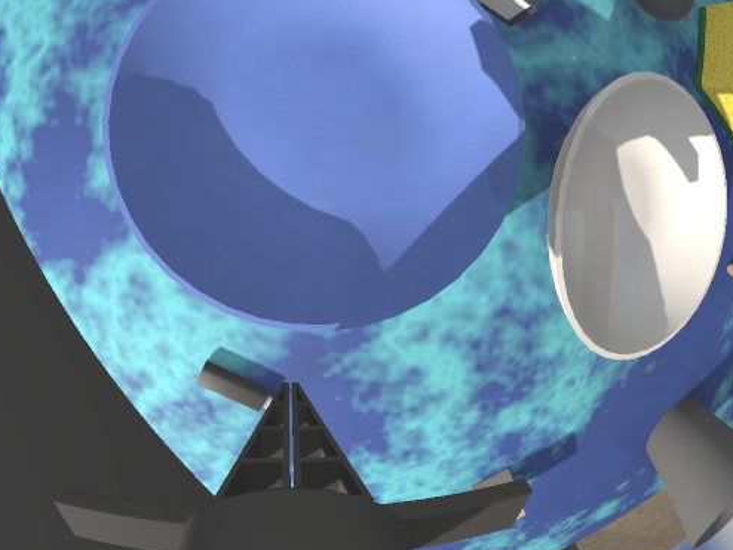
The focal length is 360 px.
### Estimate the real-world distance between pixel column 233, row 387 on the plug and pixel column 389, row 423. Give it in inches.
3.4 inches

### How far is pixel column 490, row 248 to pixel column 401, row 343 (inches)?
2.4 inches

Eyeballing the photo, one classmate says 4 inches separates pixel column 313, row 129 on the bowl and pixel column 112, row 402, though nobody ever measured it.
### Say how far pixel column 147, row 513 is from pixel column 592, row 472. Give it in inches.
12.5 inches

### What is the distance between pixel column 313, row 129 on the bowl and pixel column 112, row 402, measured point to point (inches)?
17.6 inches

